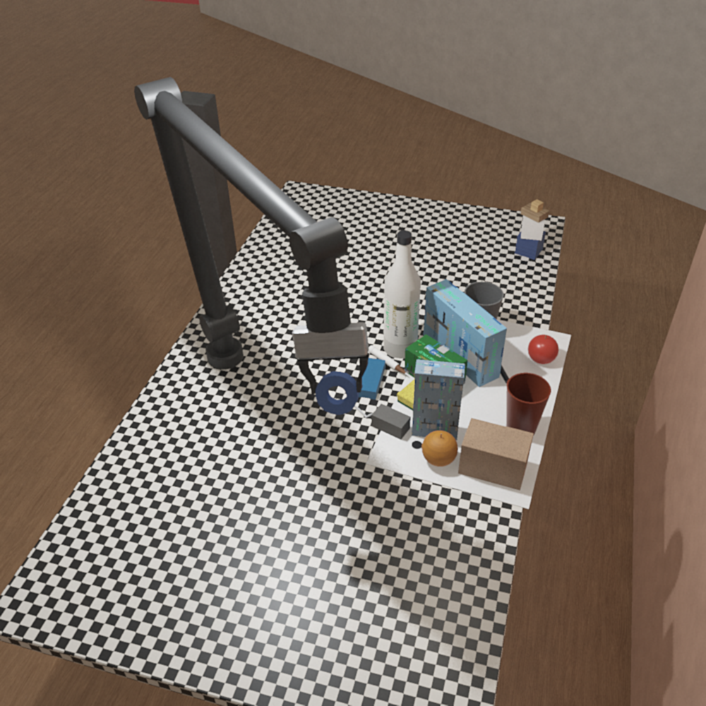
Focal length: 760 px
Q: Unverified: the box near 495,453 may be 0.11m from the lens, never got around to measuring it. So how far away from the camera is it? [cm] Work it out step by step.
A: True span ~ 11.9 cm
Endpoints: (462, 445), (527, 462)
Apparent span = sqrt((527 - 462)**2 + (462 - 445)**2) = 67 px
Depth = focal length * true span / apparent span = 760 * 11.9 / 67 = 135.0 cm
